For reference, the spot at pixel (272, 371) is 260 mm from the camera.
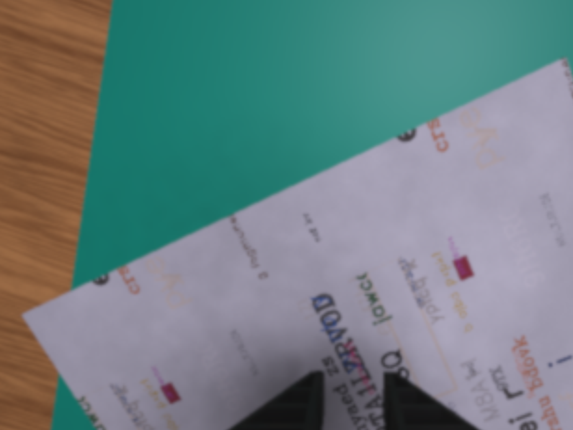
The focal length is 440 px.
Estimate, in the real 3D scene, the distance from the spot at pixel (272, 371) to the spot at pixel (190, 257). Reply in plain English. Between the spot at pixel (272, 371) and the spot at pixel (190, 257), the distance is 83 mm.
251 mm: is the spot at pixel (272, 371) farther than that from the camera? yes
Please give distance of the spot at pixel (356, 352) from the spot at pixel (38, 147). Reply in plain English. The 3D distance between the spot at pixel (356, 352) and the spot at pixel (38, 147) comes to 210 mm.
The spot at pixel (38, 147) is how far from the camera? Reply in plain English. The camera is separated from the spot at pixel (38, 147) by 269 mm.
